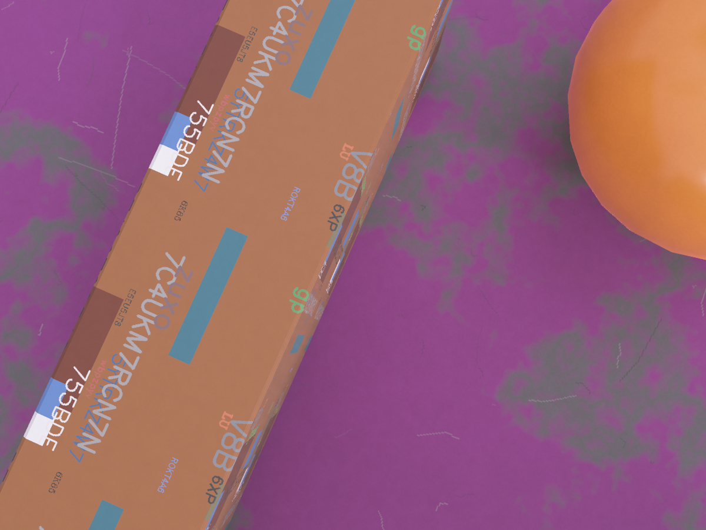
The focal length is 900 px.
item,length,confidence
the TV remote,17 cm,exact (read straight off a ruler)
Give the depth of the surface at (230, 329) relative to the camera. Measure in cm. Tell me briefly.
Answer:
Its depth is about 17.2 cm.
